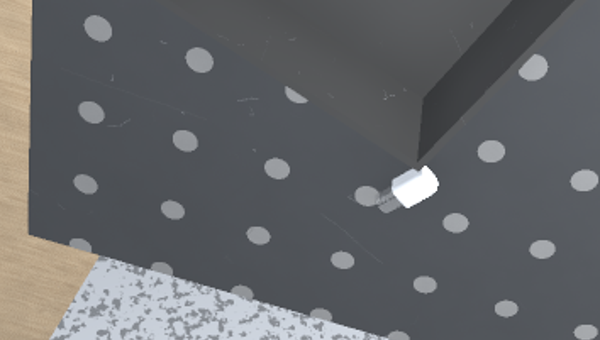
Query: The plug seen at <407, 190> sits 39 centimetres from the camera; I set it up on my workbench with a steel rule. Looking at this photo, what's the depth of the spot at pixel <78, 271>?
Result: 155.3 centimetres
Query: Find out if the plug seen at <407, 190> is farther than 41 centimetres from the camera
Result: no
